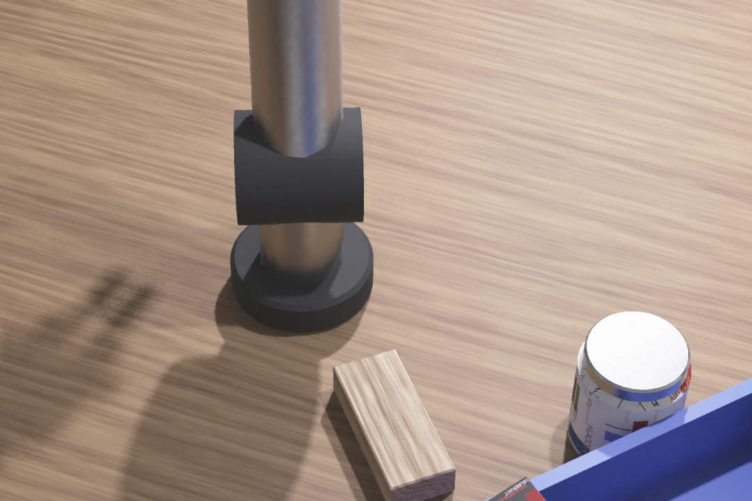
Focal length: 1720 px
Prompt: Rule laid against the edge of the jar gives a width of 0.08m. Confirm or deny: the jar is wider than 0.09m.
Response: no

